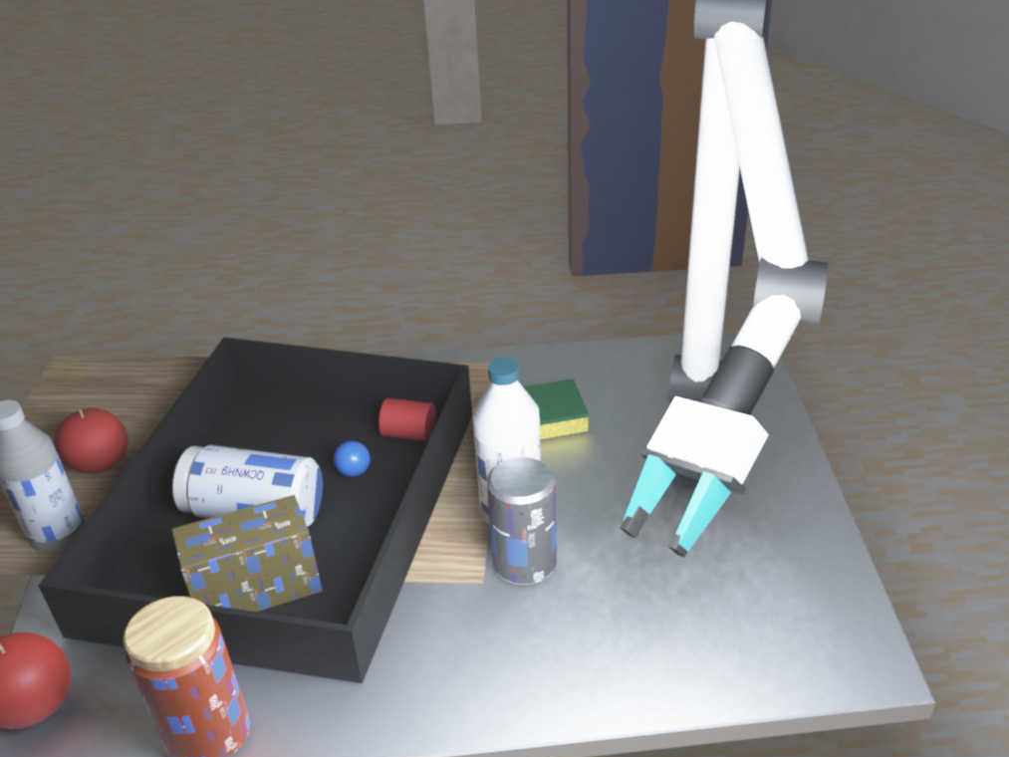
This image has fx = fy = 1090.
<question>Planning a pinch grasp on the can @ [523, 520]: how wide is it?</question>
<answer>Roughly 63 mm.</answer>
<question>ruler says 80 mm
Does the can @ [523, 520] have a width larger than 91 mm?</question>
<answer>no</answer>
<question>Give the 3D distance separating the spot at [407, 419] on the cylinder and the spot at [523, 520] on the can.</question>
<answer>Straight line: 337 mm.</answer>
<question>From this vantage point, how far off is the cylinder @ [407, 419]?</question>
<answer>1583 mm.</answer>
